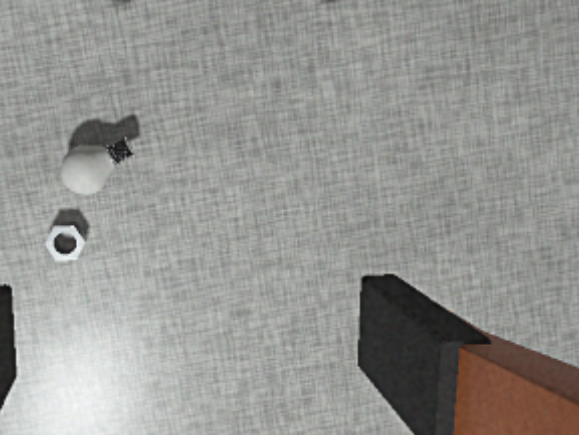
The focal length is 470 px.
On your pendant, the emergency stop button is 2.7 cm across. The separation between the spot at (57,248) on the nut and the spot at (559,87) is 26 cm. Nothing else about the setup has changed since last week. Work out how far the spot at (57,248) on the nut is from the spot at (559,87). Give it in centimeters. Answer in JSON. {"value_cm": 26}
